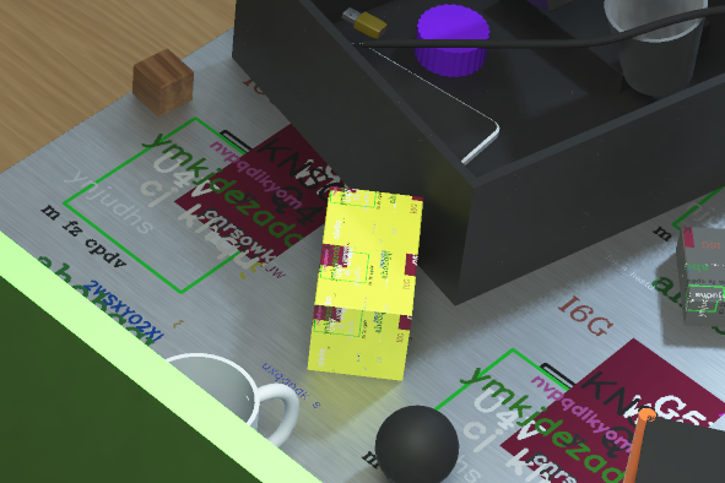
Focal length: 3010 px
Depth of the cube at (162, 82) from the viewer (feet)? 7.4 feet
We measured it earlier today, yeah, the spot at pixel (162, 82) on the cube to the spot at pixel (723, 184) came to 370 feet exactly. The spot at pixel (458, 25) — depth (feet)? 7.6 feet
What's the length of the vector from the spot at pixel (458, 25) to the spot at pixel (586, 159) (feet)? 0.8 feet
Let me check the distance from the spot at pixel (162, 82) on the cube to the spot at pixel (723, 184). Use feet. 370 feet can't be right. It looks like about 1.4 feet.
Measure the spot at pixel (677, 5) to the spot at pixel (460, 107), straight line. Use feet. 0.6 feet
